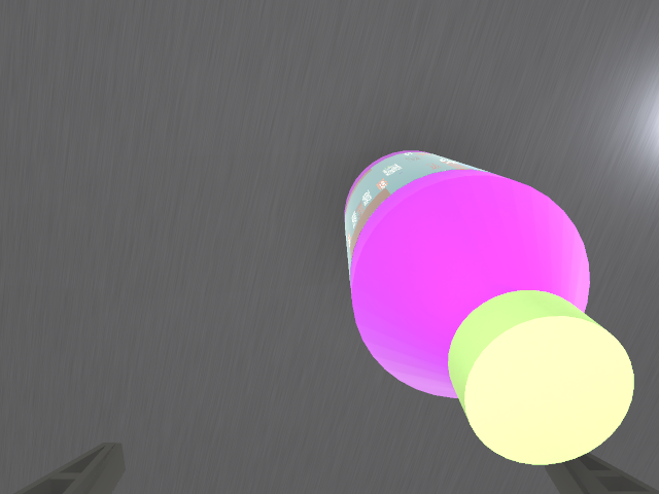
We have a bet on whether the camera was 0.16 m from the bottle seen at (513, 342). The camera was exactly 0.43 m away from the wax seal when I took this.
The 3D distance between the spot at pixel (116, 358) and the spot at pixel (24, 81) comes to 0.15 m.
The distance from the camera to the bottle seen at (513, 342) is 0.08 m.
